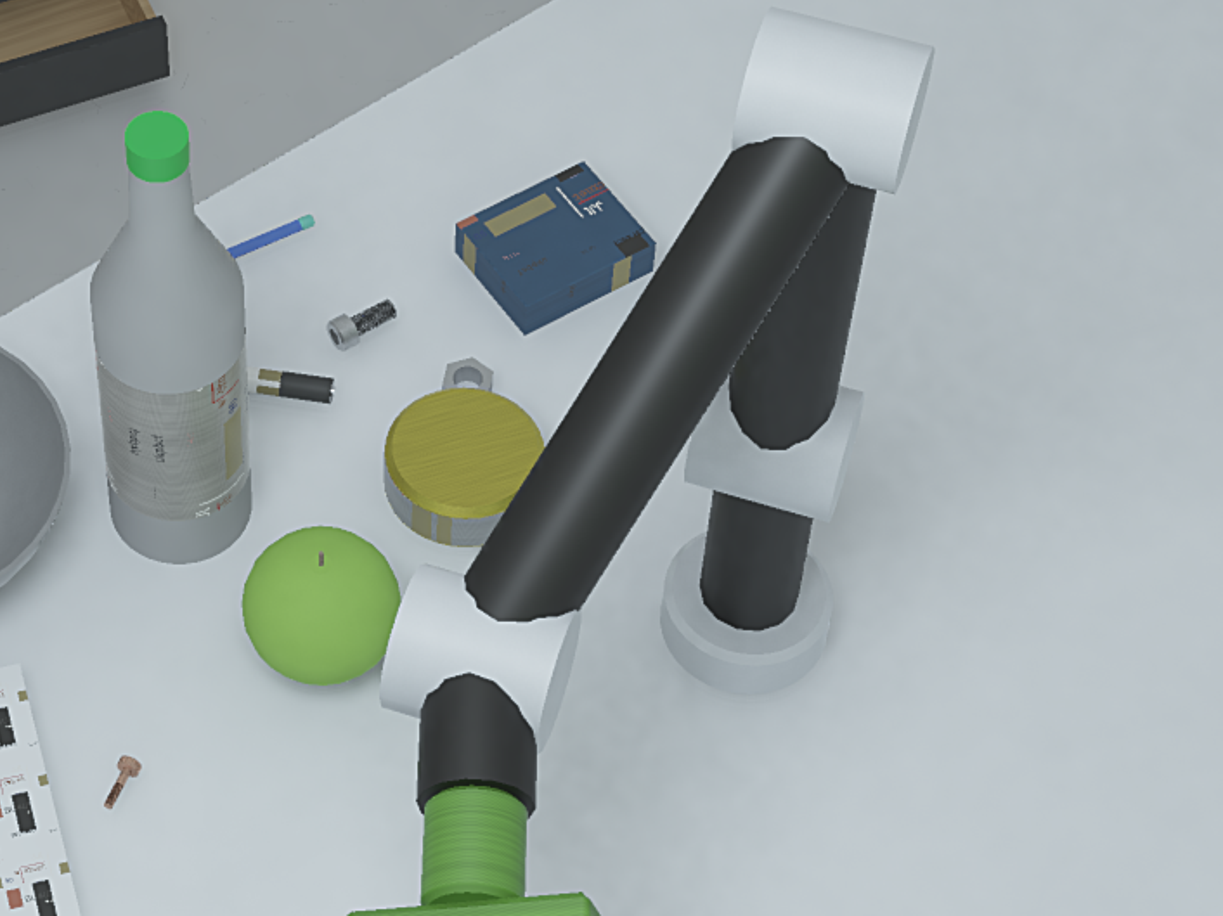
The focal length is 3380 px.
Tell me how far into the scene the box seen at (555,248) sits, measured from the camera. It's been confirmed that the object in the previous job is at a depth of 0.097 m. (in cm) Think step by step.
Real size: about 9.2 cm
Opposite edges: (482, 283), (627, 211)
Size in the image = sqrt((627 - 482)^2 + (283 - 211)^2) = 162 px
Distance = focal length * real size / size in the image = 3380 * 9.2 / 162 = 192.0 cm
